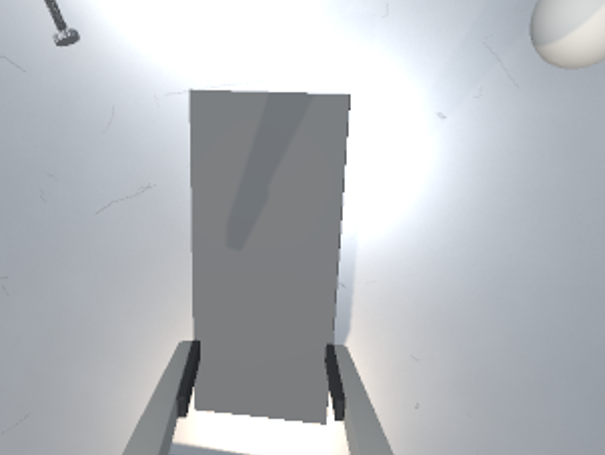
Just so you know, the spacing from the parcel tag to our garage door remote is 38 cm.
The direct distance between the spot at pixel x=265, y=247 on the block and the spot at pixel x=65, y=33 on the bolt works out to 9 cm.
